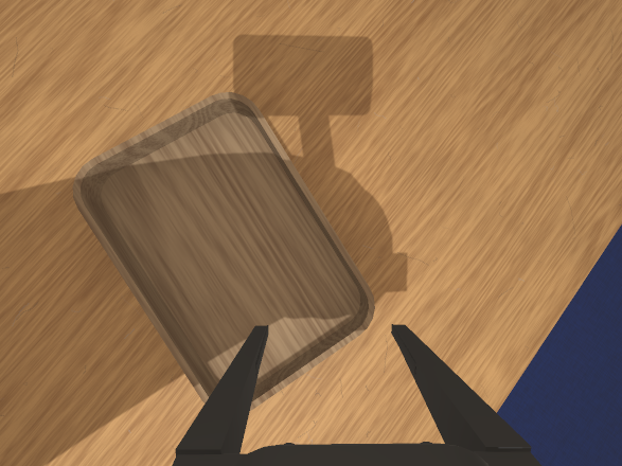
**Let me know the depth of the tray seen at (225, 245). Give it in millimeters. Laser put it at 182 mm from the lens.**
No need to estimate: it's 182 mm.

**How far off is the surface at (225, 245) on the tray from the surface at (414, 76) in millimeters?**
196 mm

